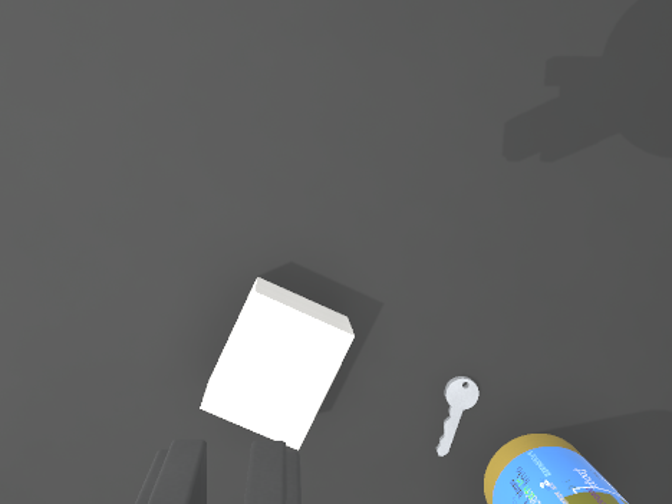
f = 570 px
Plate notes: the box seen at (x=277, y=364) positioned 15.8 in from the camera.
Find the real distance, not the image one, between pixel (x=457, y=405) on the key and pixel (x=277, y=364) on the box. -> It comes to 6.2 in.
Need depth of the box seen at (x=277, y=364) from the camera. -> Depth: 15.8 in.
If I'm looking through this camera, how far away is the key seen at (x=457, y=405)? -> 18.4 in from the camera.
